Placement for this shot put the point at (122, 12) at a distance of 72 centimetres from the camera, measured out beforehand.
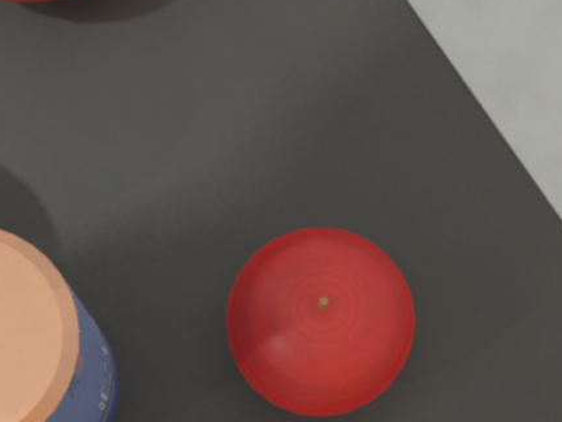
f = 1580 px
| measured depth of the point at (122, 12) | 72 centimetres |
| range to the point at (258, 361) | 62.7 centimetres |
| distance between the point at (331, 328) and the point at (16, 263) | 13.5 centimetres |
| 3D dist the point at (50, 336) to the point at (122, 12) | 22.7 centimetres |
